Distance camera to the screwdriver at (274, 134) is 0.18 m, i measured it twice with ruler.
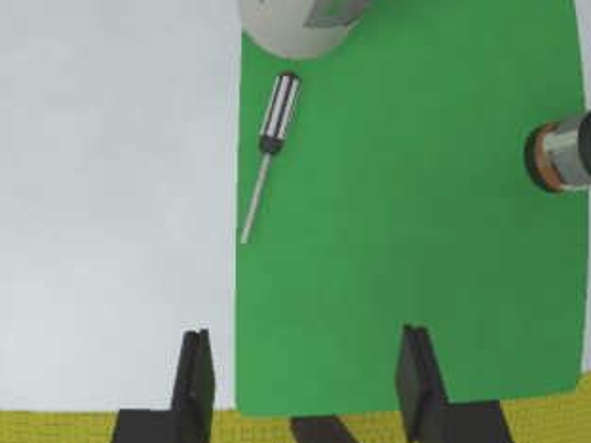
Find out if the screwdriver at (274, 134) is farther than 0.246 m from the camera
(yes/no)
No
